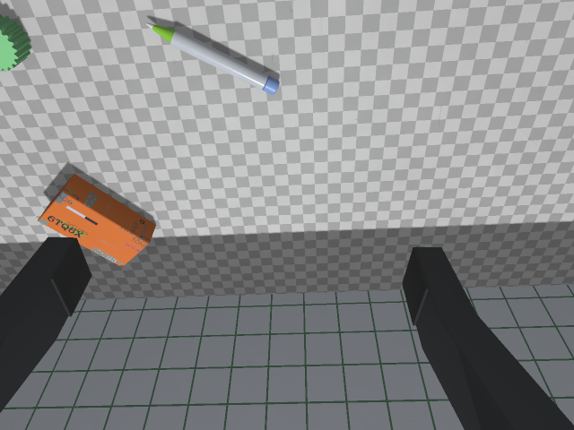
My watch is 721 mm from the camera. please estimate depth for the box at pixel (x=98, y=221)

The camera is 413 mm from the box at pixel (x=98, y=221).

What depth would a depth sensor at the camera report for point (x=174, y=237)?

Approximately 469 mm.

